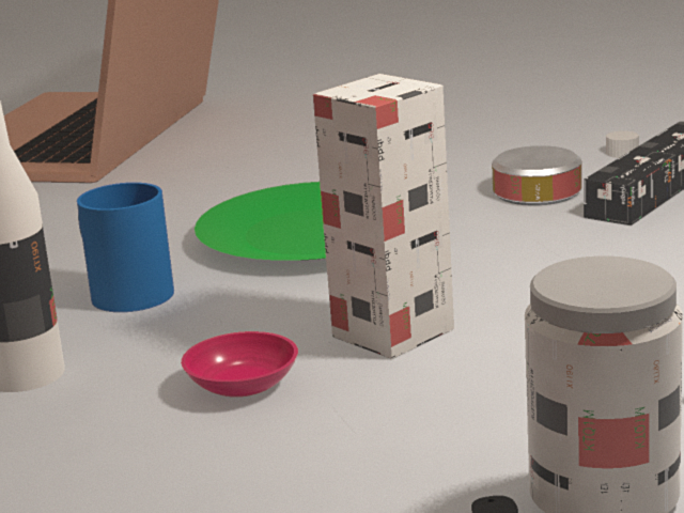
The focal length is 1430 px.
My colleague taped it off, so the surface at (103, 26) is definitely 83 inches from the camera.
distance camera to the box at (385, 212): 37 inches.
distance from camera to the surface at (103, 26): 83 inches.
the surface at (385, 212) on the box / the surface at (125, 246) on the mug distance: 9 inches.
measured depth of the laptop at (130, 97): 56 inches.
